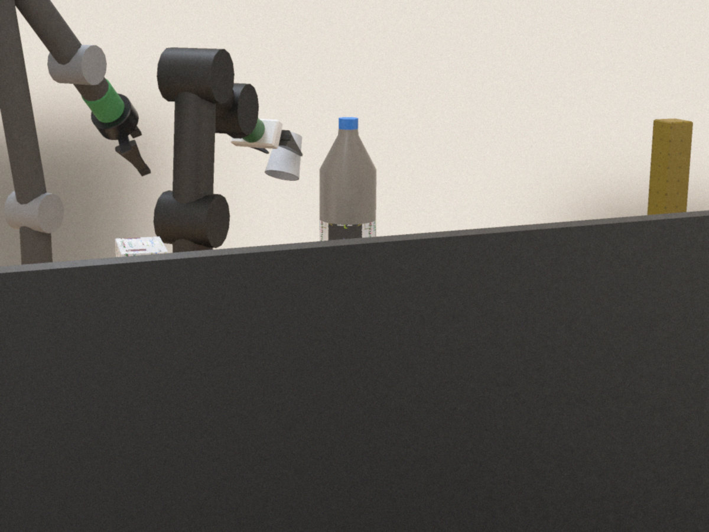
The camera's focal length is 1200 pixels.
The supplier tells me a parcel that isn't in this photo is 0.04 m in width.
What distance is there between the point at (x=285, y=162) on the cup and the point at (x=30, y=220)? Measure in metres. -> 0.65
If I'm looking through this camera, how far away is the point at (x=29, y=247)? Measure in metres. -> 1.93
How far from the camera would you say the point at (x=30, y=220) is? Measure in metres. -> 1.91
